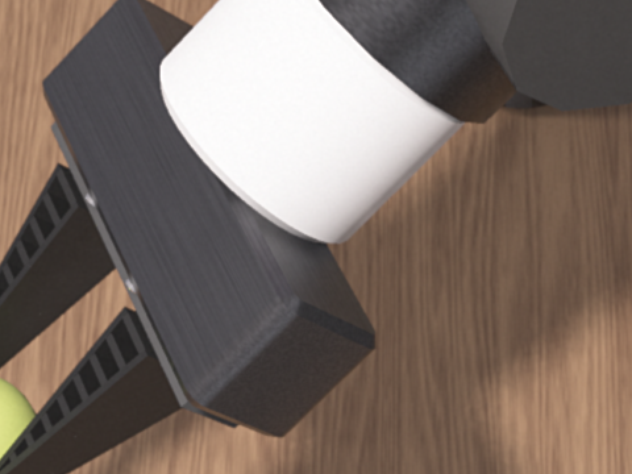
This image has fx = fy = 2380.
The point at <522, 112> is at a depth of 101 centimetres.
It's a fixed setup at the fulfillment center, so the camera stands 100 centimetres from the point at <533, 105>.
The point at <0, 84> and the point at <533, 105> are 23 centimetres apart.
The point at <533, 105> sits 100 centimetres from the camera.
